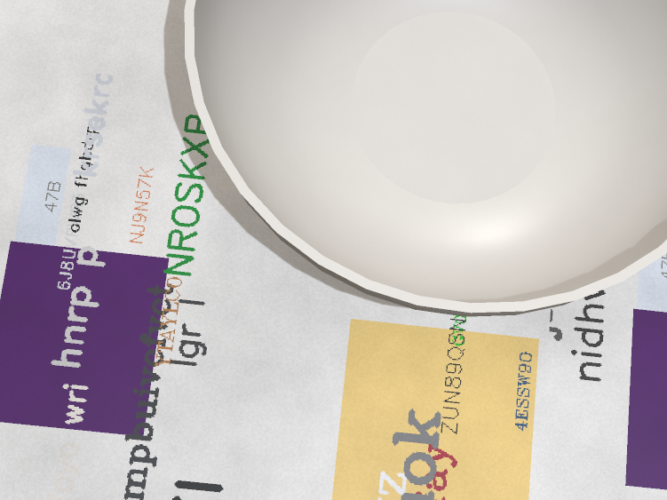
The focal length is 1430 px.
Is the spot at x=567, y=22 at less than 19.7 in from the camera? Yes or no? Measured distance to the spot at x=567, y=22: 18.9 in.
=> Yes
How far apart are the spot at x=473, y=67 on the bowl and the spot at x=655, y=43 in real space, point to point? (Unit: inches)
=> 2.4
